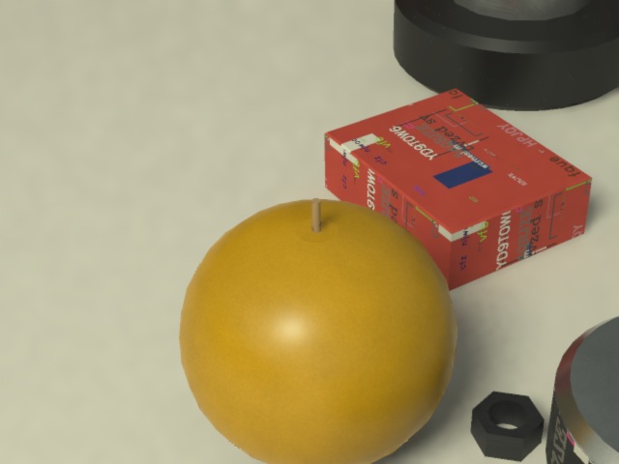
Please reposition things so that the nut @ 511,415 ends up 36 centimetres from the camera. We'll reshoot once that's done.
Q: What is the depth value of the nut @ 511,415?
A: Along the camera's viewing axis, the nut @ 511,415 is 38.1 centimetres out.
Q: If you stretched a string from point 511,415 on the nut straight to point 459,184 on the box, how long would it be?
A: The direct distance between point 511,415 on the nut and point 459,184 on the box works out to 10.1 centimetres.
